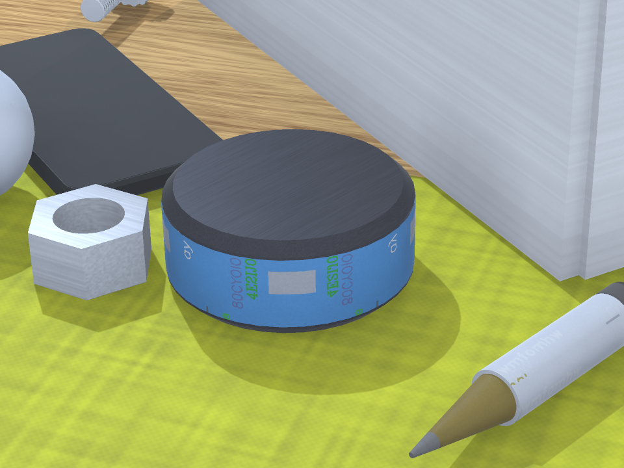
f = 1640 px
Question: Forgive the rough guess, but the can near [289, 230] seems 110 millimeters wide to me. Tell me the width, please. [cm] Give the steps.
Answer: Distance from the camera ≈ 54.2 cm
Edges: (163, 231), (415, 231)
Size in pixels = 415 - 163 = 252 px
Actual size = distance from the camera × size in pixels / focal length = 54.2 × 252 / 1640 = 8.3 cm
